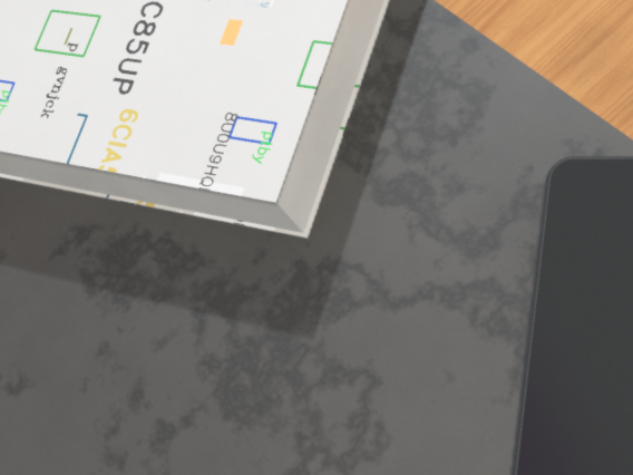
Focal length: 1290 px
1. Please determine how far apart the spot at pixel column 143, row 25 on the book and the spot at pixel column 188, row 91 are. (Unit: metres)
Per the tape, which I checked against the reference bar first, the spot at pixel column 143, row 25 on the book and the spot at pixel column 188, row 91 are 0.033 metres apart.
0.033
